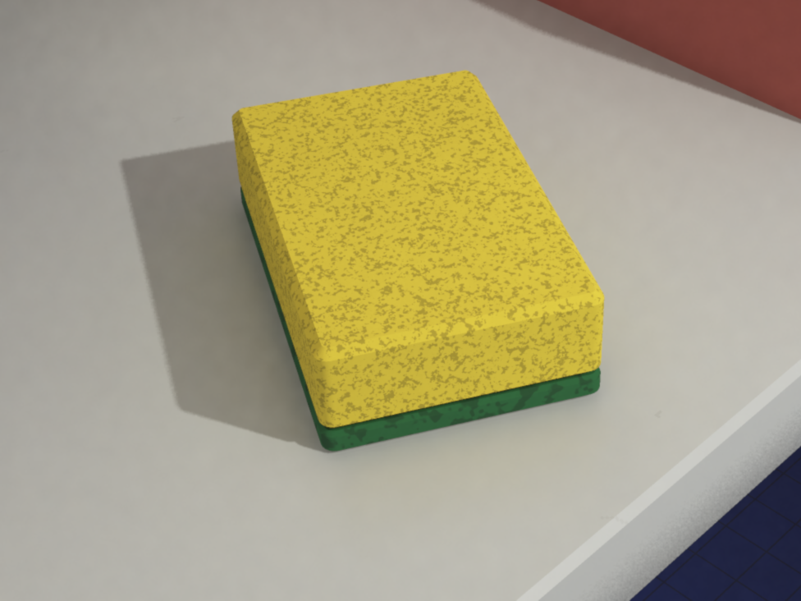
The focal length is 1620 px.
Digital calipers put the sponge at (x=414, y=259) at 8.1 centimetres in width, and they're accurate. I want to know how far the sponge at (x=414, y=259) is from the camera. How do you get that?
Real size = 8.1 cm, as given
Opposite edges: (268, 284), (559, 219)
Apparent size = sqrt((559 - 268)^2 + (284 - 219)^2) = 298 px
Distance from the camera = focal length * real size / apparent size = 1620 * 8.1 / 298 = 44.0 cm
